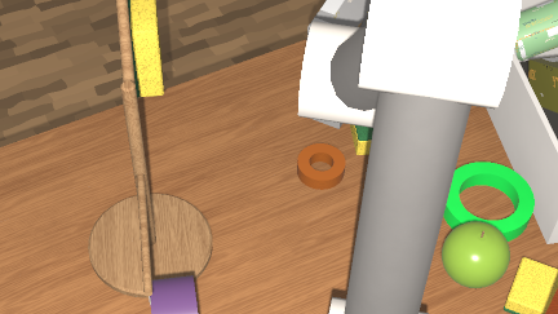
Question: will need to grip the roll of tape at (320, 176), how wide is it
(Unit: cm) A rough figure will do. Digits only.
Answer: 6

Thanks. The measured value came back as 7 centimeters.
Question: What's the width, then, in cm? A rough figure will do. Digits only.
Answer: 7

